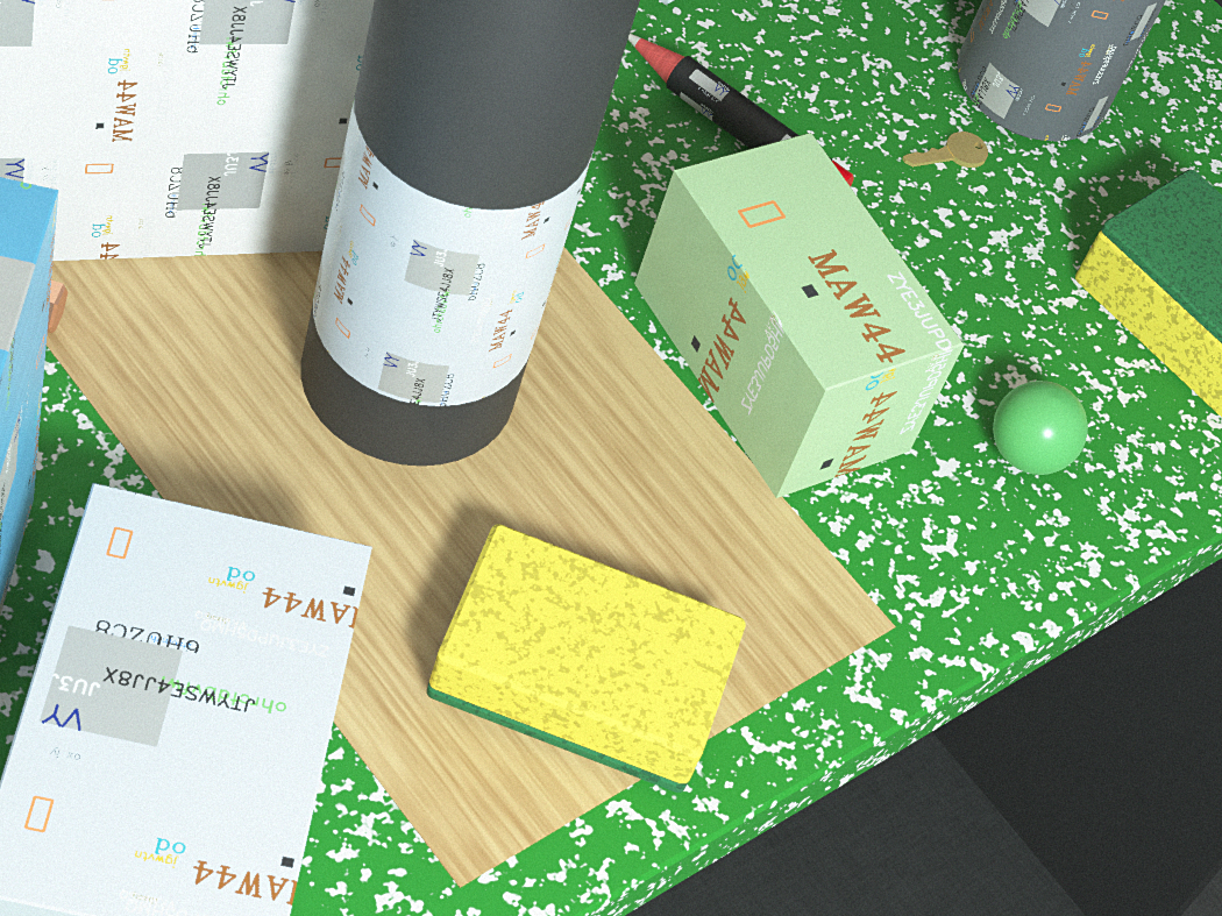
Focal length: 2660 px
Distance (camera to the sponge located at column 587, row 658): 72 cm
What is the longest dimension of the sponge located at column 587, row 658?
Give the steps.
Depth: about 72.0 cm (your figure)
Endpoints: (457, 608), (717, 708)
Apparent size = sqrt((717 - 457)^2 + (708 - 608)^2) = 279 px
Actual size = depth * apparent size / focal length = 72.0 * 279 / 2660 = 7.6 cm
